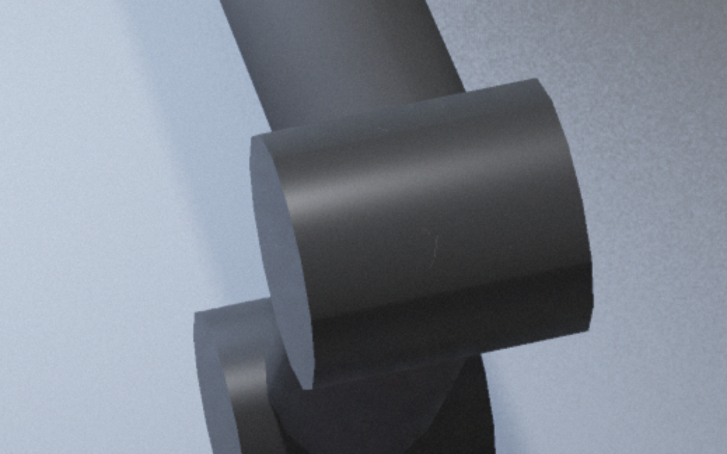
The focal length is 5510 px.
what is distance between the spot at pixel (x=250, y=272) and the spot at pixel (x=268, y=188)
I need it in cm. 47 centimetres
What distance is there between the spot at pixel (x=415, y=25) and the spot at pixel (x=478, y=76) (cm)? 48 centimetres
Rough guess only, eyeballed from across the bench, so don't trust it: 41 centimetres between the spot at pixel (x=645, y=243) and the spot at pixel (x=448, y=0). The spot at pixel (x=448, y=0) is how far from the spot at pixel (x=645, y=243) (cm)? 17 centimetres
